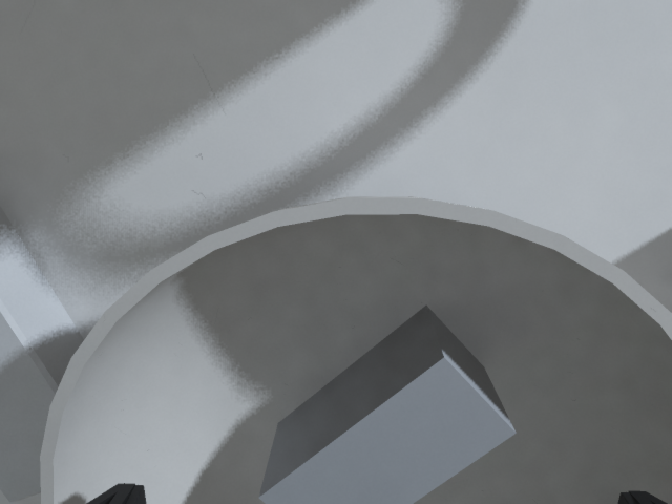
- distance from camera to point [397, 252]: 126 millimeters.
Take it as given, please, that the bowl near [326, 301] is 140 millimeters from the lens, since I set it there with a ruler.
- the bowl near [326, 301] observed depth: 140 millimeters.
